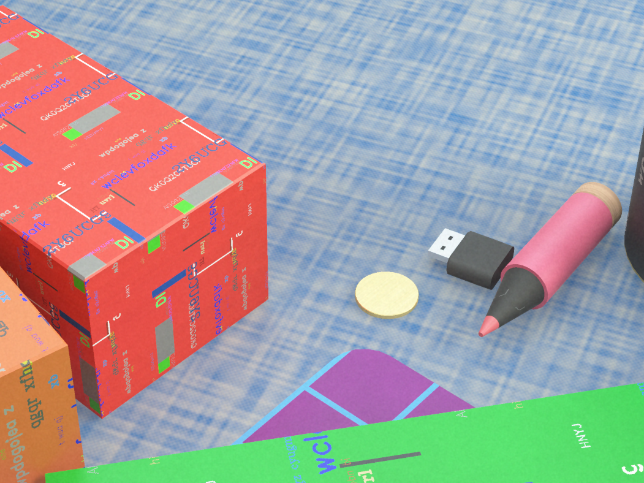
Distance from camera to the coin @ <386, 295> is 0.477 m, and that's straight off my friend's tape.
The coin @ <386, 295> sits 0.477 m from the camera.
